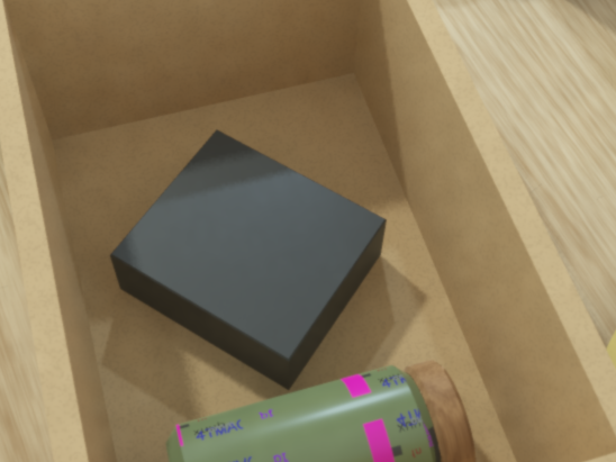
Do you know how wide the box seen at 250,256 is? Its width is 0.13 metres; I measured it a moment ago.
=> No need to estimate: it's 0.13 metres.
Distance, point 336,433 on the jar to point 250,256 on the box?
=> Straight line: 0.13 metres.
